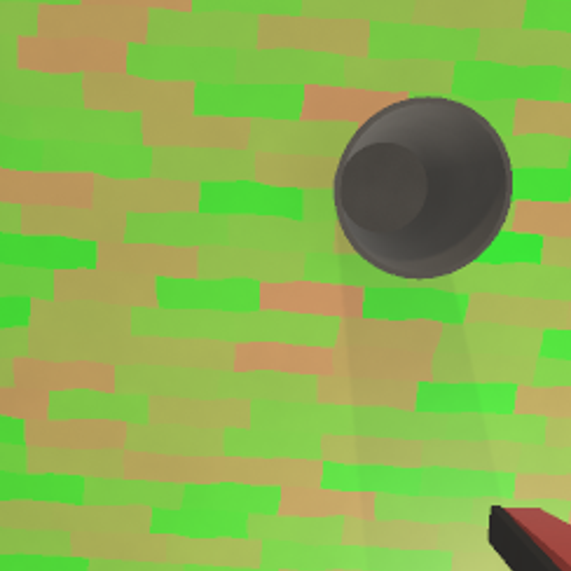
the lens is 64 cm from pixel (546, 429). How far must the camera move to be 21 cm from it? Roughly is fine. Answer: That would be 43 cm.
